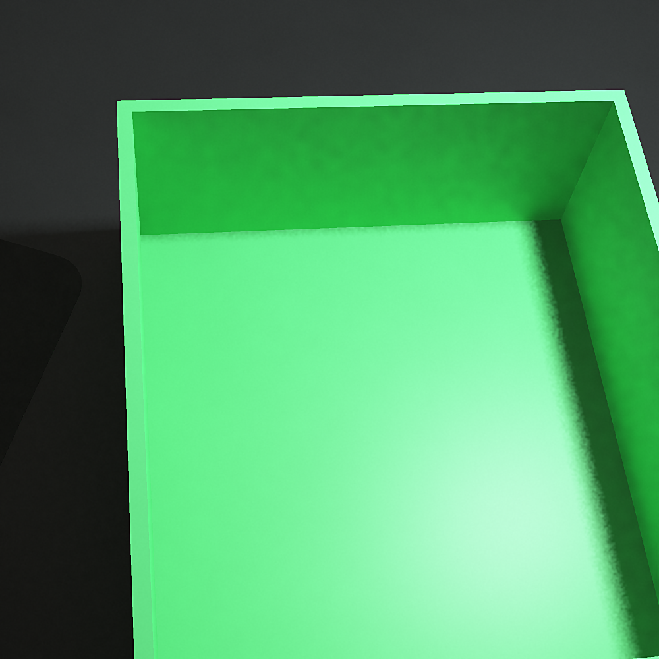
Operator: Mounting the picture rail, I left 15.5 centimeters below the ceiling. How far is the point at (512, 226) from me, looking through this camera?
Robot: I'd say 57.7 centimeters.
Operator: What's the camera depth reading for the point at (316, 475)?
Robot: I'd estimate 50.1 centimeters.
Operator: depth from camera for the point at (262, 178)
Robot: Roughly 52.7 centimeters.
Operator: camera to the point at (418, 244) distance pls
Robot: I'd say 56.6 centimeters.
